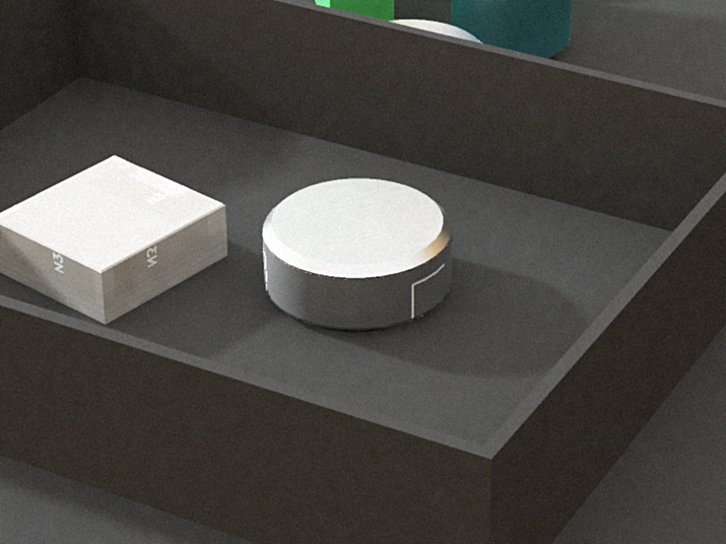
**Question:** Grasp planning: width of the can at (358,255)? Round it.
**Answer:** Maybe 8 centimeters.

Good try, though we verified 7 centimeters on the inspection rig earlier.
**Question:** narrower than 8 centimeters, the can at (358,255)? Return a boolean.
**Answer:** true

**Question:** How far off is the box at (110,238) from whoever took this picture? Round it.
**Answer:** The camera is 88 centimeters from the box at (110,238).

